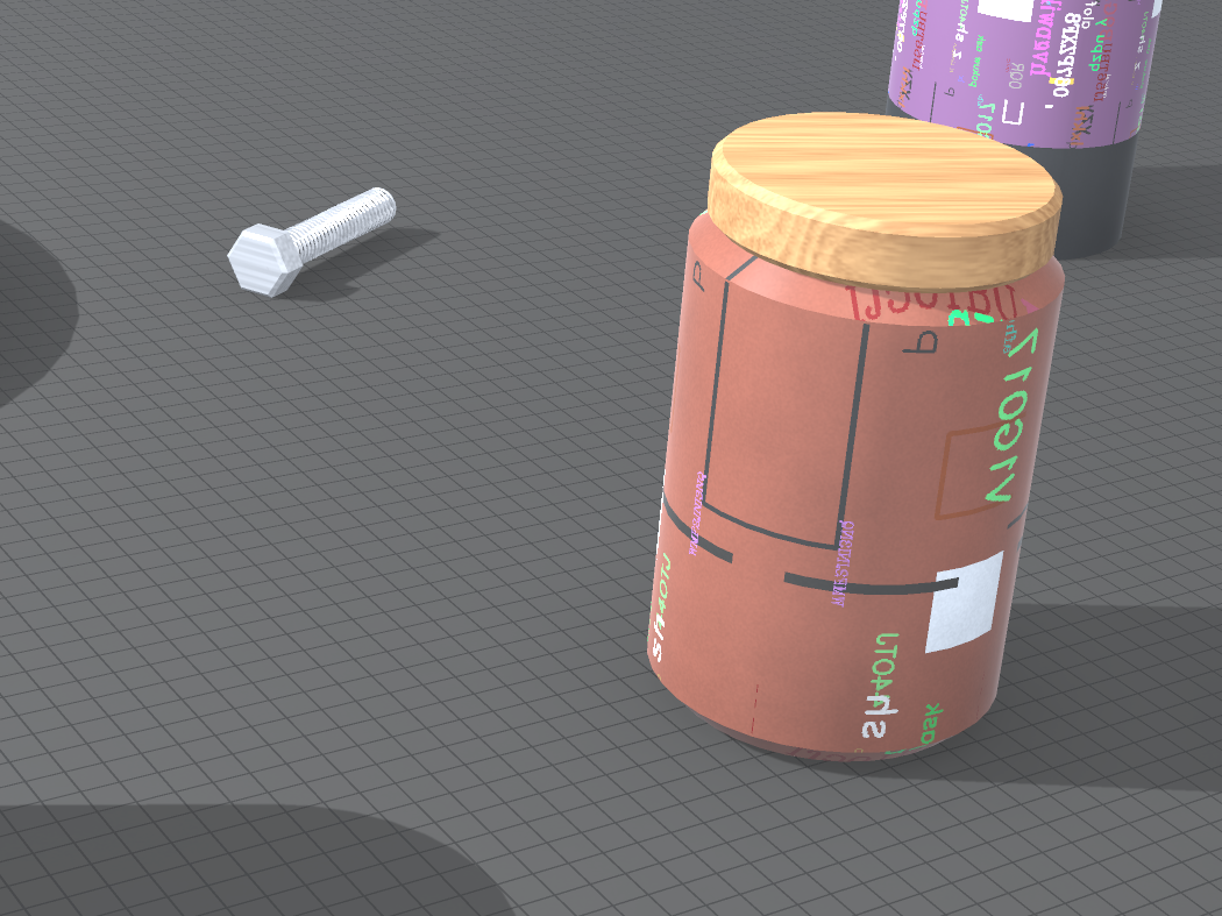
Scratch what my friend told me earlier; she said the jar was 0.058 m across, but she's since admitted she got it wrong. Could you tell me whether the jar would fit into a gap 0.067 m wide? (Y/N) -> N.
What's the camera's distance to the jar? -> 0.548 m.
